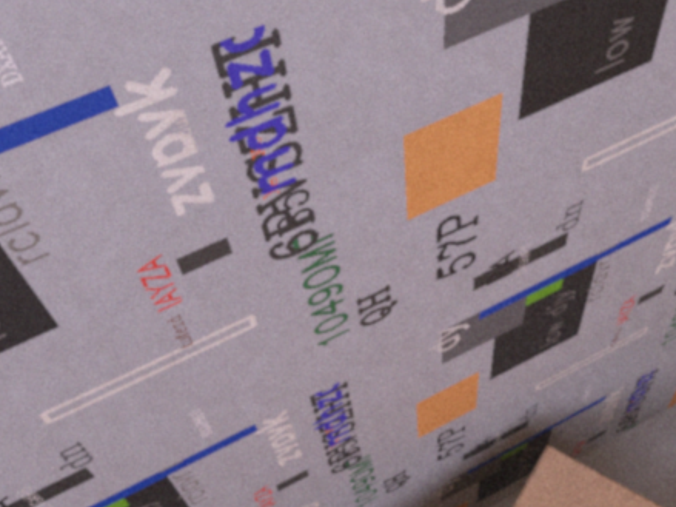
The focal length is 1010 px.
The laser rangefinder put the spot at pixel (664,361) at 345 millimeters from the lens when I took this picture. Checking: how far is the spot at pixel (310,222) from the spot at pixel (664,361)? 212 millimeters
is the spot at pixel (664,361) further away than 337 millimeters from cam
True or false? true
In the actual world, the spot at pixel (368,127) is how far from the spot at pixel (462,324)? 89 millimeters
